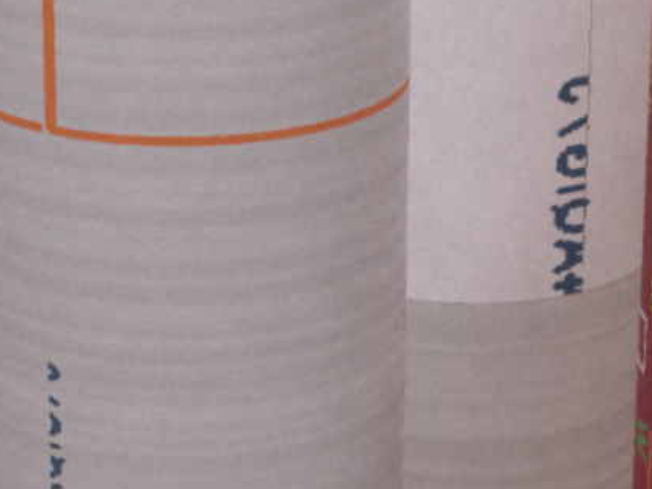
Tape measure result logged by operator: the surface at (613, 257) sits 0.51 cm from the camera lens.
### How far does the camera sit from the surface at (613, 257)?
It looks closer to 0.507 m, so I'd double-check that 0.51 cm.

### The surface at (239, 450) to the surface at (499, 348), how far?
0.136 m

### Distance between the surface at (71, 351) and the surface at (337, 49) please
0.046 m

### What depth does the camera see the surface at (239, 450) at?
0.372 m

